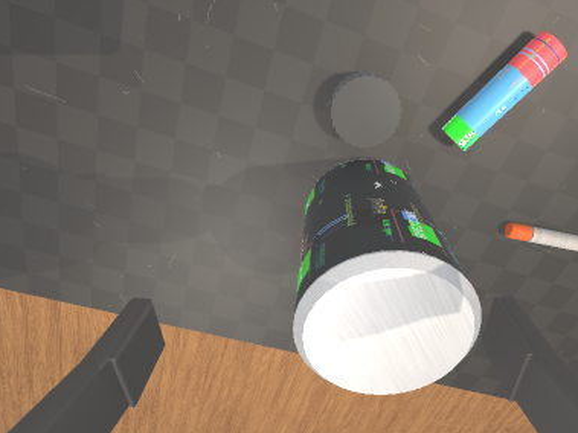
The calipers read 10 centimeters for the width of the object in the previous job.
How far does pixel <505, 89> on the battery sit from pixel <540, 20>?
roughly 4 centimeters
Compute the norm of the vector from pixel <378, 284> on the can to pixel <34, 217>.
23.3 centimeters or so.
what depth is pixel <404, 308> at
Around 12.9 centimeters.
